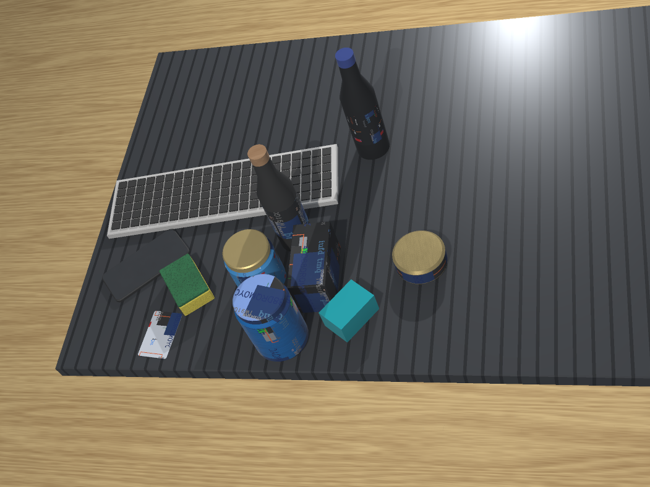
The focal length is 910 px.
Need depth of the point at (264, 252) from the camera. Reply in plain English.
Maybe 145 centimetres.
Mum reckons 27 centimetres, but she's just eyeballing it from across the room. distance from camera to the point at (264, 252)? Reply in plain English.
Maybe 145 centimetres.
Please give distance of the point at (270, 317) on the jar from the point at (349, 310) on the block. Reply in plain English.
The distance is about 14 centimetres.
